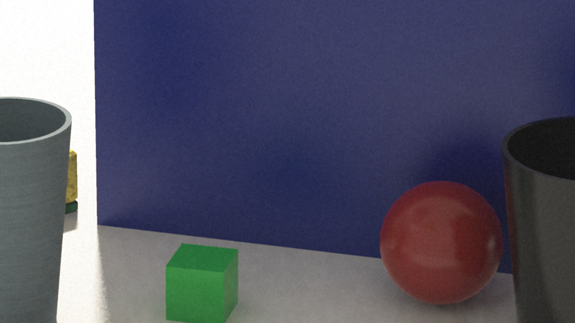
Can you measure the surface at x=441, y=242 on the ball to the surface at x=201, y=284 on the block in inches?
4.8
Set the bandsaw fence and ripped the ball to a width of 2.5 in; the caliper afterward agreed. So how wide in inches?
2.5
